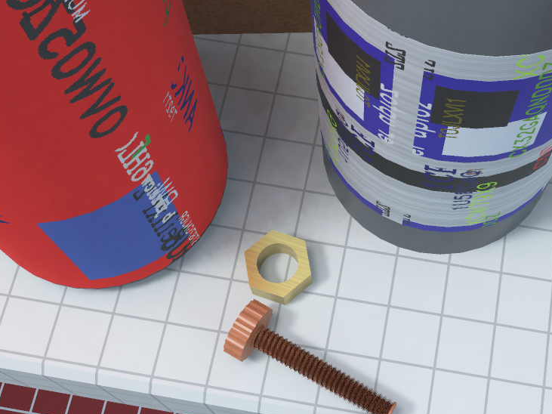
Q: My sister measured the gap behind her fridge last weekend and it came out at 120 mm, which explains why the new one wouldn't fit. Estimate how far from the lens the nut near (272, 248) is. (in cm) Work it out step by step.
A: Physical size: about 1.3 cm
Edge pixels: (247, 272), (308, 262)
Apparent size = sqrt((308 - 247)^2 + (272 - 262)^2) = 62 px
Focal length: about 920 px
Depth = focal length * physical size / apparent size = 920 * 1.3 / 62 = 19.3 cm
